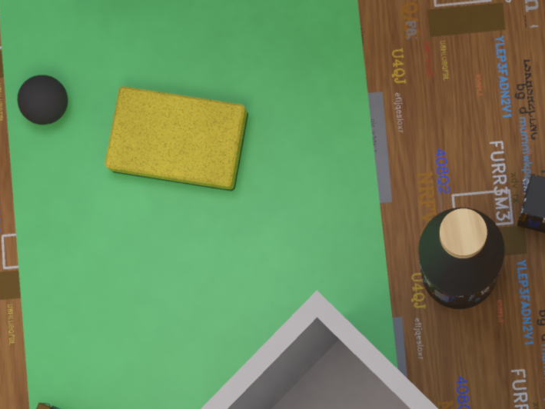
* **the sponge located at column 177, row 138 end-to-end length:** 10.4 centimetres
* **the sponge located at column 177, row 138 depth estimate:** 119.6 centimetres
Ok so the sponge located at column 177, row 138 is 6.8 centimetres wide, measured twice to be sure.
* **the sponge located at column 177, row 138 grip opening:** 6.8 centimetres
